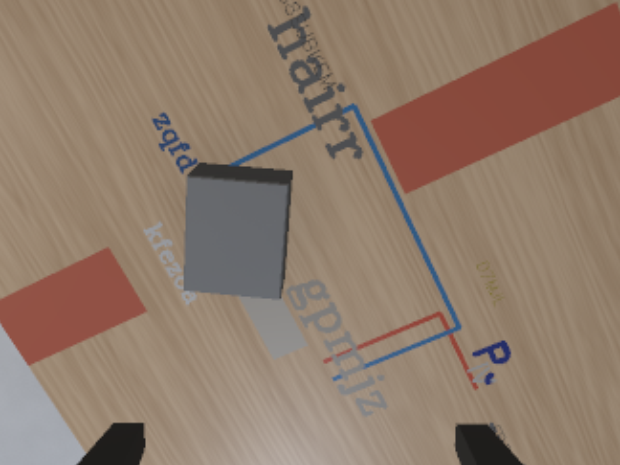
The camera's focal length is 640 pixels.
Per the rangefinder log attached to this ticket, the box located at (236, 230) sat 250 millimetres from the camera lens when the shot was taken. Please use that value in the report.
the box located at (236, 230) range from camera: 250 millimetres
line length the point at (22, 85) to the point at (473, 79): 185 millimetres
